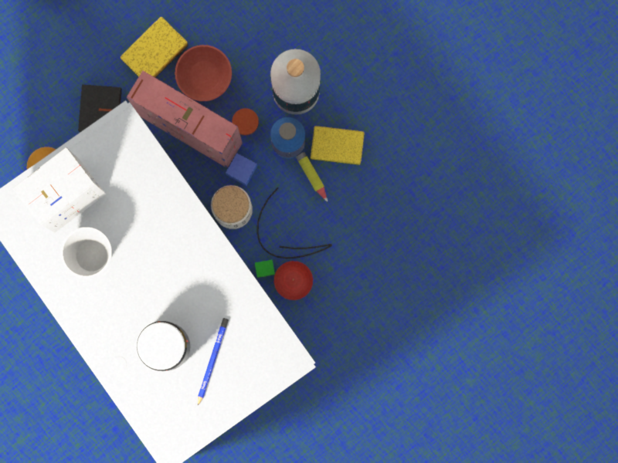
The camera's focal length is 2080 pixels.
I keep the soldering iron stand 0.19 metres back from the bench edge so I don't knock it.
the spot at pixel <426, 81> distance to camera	3.91 metres
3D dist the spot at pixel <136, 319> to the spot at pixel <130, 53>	0.77 metres
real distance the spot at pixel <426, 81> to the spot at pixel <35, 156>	0.74 metres
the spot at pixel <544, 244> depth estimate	3.89 metres
